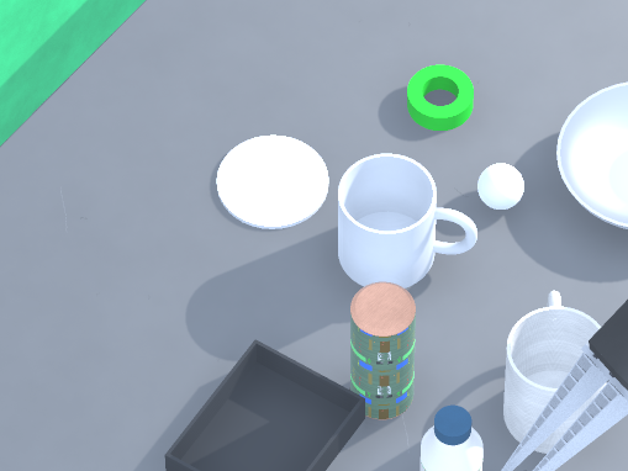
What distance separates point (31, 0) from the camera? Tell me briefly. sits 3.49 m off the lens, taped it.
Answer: That's 3.49 m.
